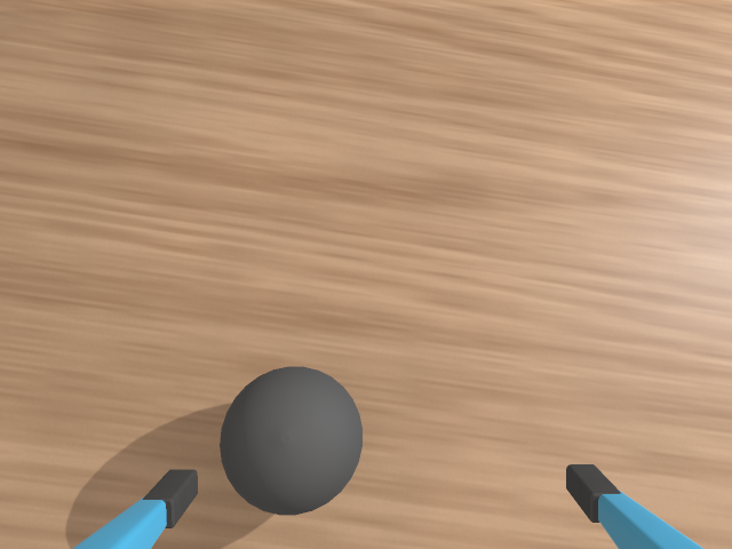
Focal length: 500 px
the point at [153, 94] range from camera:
21.4 centimeters
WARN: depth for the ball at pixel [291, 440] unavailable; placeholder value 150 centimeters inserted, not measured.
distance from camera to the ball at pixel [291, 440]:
13.3 centimeters
